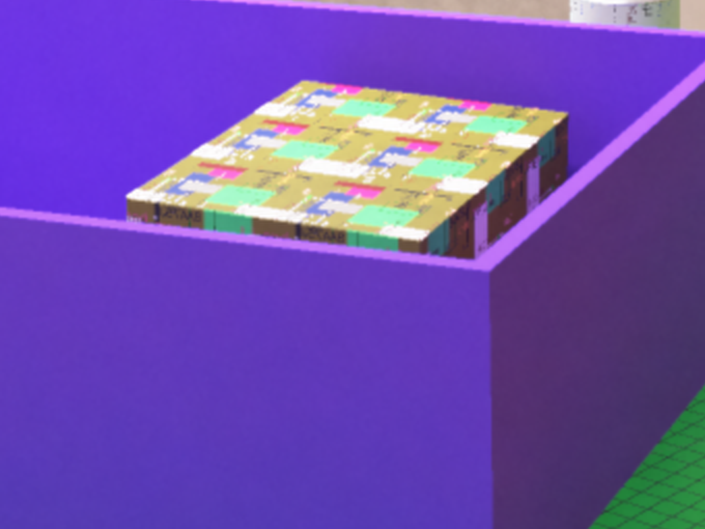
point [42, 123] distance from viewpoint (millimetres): 1598
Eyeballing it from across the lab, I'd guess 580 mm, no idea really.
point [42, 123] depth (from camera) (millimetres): 1598
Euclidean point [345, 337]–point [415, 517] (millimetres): 84
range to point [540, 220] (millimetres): 1122
